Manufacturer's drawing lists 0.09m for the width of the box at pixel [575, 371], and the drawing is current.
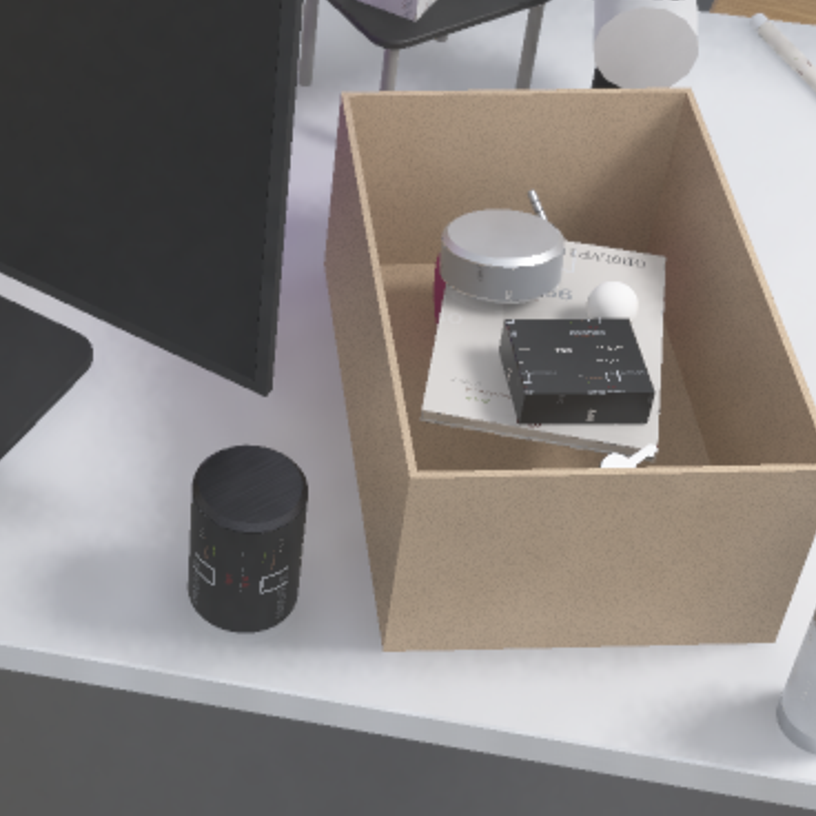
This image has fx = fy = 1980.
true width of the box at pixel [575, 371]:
0.09m
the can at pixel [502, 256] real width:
0.08m
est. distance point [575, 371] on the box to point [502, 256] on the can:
0.11m
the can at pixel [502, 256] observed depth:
1.33m
